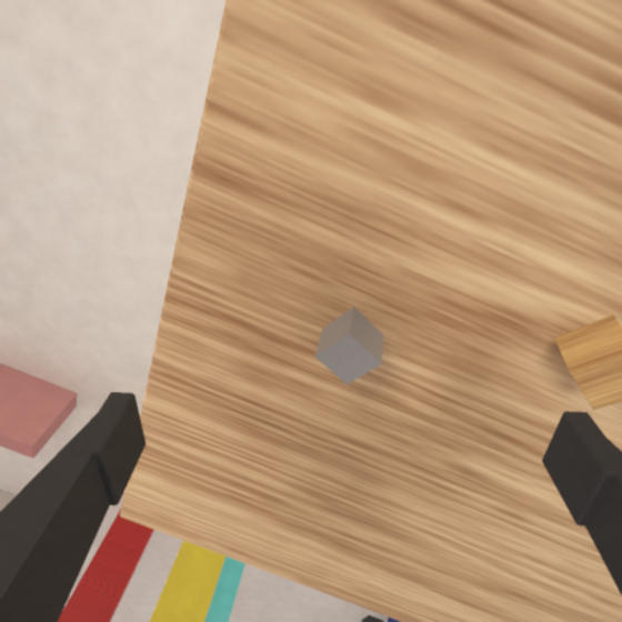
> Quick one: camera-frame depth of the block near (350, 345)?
7 inches
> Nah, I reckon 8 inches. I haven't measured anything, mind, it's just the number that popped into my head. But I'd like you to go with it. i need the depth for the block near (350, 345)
7 inches
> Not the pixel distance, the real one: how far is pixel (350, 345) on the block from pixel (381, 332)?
1 inch
